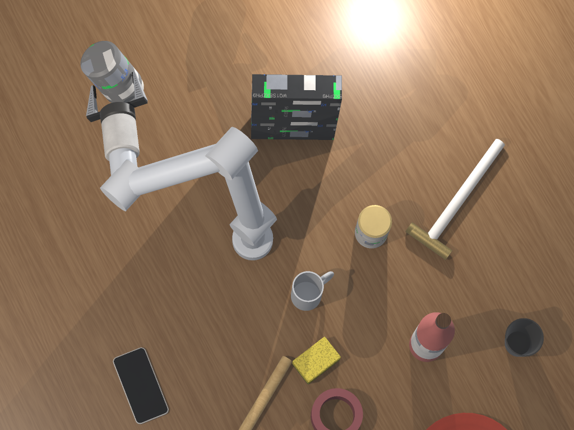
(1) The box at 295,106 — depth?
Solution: 3.3 metres
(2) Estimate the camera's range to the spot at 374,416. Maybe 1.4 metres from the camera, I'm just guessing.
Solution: 3.38 metres
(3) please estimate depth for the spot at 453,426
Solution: 3.37 metres
